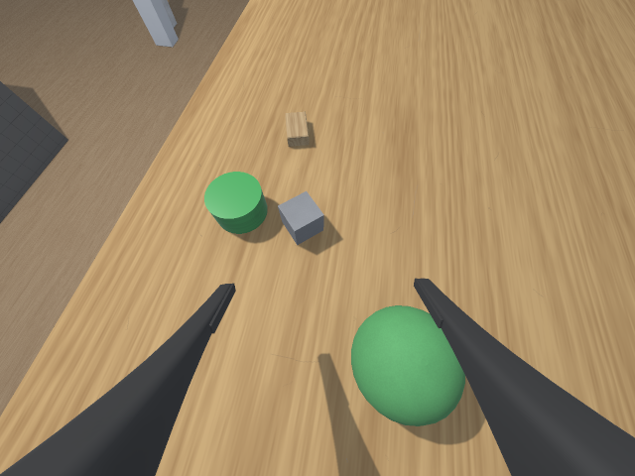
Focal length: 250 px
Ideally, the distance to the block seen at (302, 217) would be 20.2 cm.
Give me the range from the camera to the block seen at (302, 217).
I'd estimate 20.7 cm.

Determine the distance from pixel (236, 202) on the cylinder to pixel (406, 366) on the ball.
It's about 17.2 cm.

